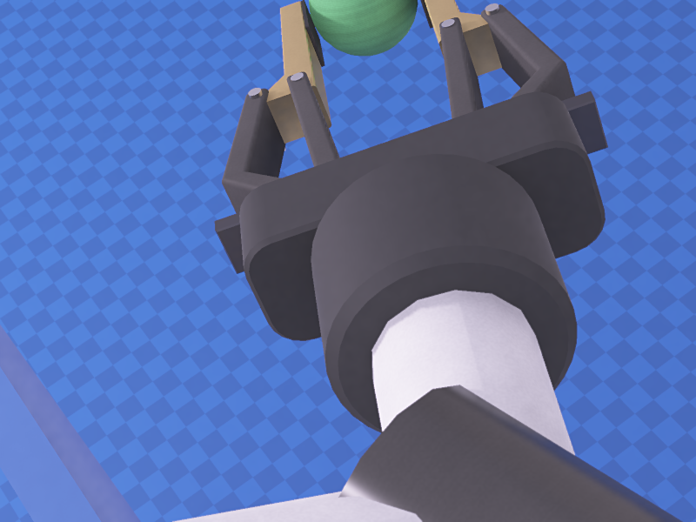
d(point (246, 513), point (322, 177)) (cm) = 13.9
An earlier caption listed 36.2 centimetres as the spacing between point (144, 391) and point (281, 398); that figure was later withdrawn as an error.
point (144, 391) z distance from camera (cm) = 172.1
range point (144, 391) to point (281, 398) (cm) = 16.6
